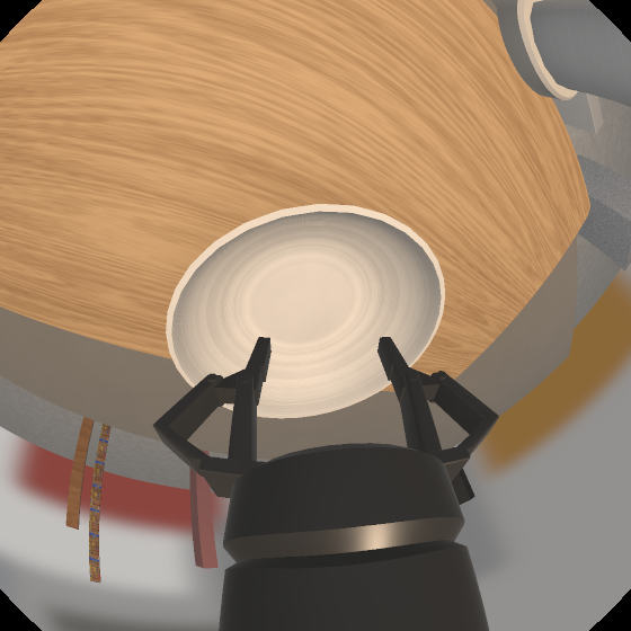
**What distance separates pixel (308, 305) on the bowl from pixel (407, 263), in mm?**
69 mm

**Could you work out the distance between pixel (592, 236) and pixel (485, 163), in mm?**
2060 mm

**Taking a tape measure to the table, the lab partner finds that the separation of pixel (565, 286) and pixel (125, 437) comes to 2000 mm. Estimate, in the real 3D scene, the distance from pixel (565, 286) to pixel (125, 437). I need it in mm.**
2000 mm

